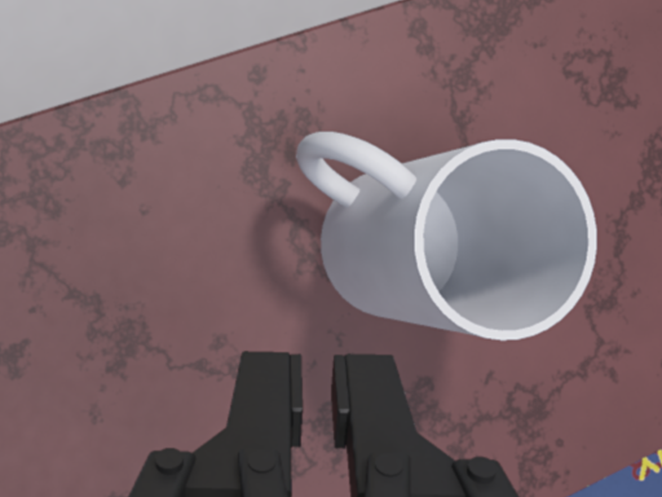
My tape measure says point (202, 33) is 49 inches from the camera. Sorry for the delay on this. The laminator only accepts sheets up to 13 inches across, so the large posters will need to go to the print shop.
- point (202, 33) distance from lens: 49 inches.
